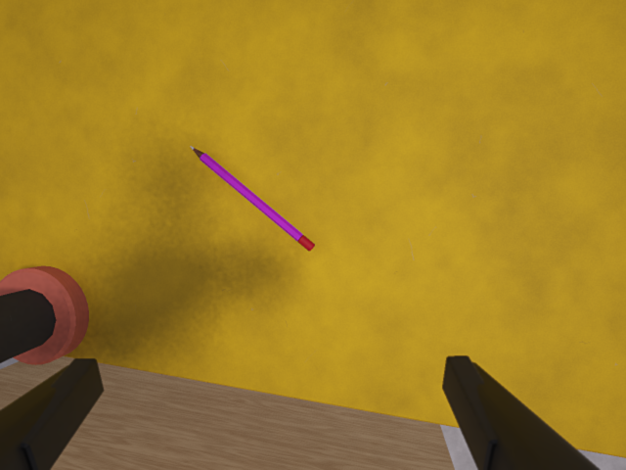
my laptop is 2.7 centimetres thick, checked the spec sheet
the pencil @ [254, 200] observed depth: 33.3 centimetres.
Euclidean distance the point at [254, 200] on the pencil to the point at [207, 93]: 10.3 centimetres.
